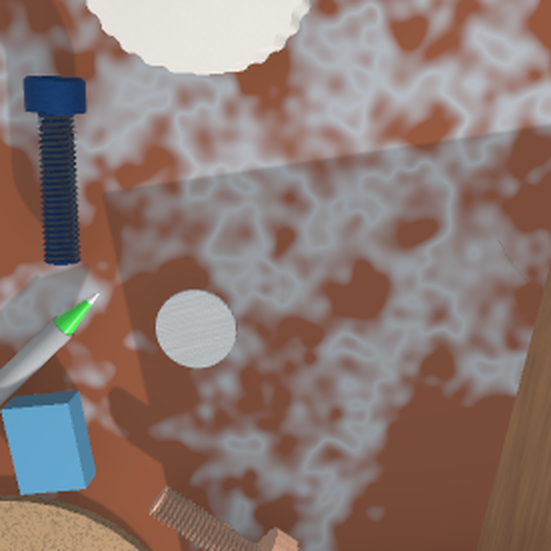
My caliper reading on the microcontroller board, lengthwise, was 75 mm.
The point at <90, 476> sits 256 mm from the camera.
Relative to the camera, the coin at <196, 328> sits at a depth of 246 mm.
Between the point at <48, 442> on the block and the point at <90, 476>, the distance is 17 mm.
